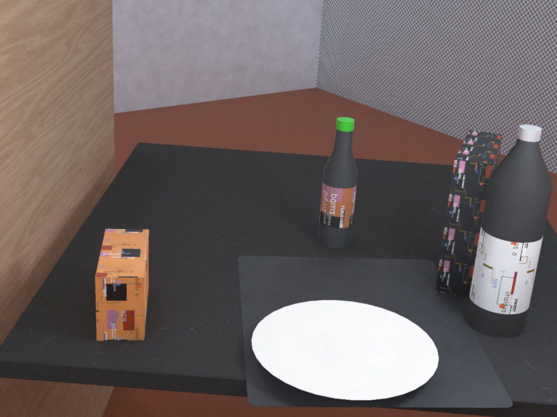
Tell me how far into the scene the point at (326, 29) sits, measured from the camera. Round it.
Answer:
525 cm.
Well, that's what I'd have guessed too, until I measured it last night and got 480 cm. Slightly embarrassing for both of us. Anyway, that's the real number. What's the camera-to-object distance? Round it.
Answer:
480 cm.
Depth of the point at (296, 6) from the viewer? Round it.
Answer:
467 cm.
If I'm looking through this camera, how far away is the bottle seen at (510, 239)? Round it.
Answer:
107 cm.
